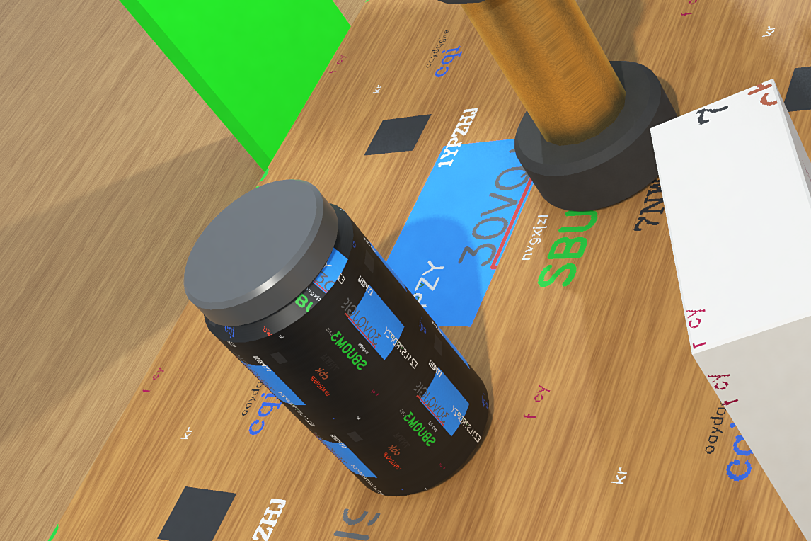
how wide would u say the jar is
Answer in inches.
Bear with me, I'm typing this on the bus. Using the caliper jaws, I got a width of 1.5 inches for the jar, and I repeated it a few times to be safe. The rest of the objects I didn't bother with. 1.5 inches wide.
